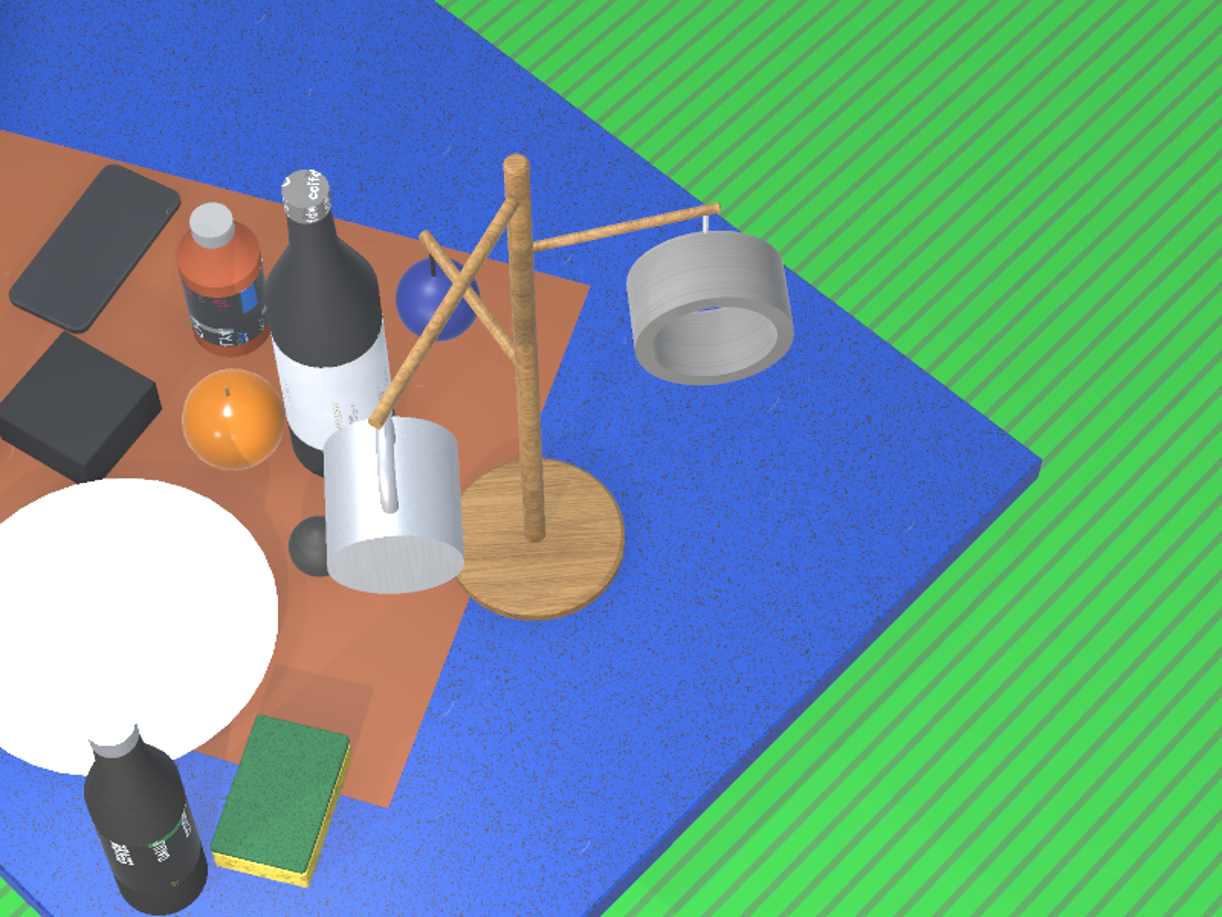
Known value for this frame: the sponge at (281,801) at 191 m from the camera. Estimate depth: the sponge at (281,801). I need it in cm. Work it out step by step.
191 m can't be right, so I'll go by the picture.
Physical size ≈ 7.0 cm
Endpoints: (232, 784), (332, 817)
Size in the image = √((332 − 232)² + (817 − 784)²) = 105 px
Focal length ≈ 2890 px
Distance = focal length × physical size ÷ size in the image = 2890 × 7.0 ÷ 105 = 192.7 cm
